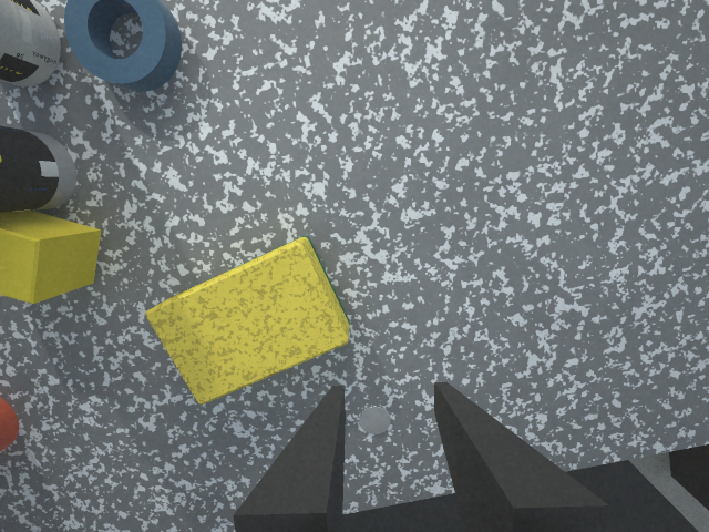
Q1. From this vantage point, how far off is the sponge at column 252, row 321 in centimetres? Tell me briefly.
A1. Maybe 22.8 cm.

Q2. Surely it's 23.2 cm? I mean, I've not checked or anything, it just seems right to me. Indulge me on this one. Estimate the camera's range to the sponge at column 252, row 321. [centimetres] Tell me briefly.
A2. I'd estimate 22.8 cm.

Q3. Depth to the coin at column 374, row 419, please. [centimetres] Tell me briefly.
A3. Somewhere near 27.7 cm.

